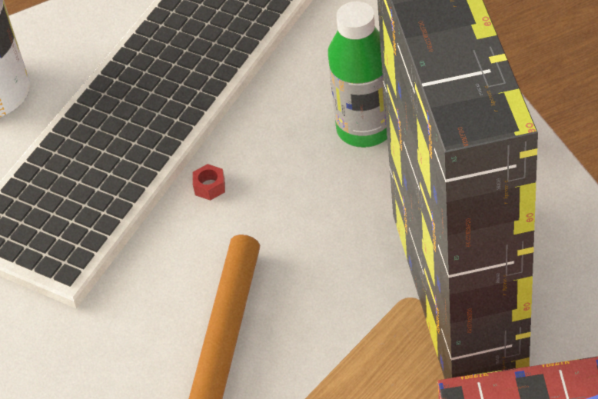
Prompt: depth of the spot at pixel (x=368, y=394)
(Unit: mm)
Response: Roughly 1161mm

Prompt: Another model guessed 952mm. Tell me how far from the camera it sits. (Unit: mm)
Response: Roughly 1161mm

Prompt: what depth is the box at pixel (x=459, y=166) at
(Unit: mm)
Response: Roughly 945mm

